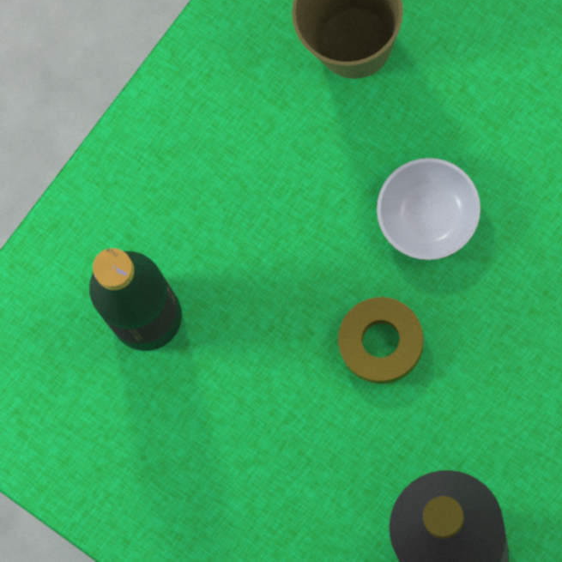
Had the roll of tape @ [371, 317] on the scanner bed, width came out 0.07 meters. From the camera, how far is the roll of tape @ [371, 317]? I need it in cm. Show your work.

Actual size = 7.0 cm (from the question)
Opposite edges: (338, 340), (423, 340)
Size in pixels = 423 - 338 = 85 px
Focal length ≈ 3650 px
Distance = focal length × actual size / size in pixels = 3650 × 7.0 / 85 = 300.6 cm
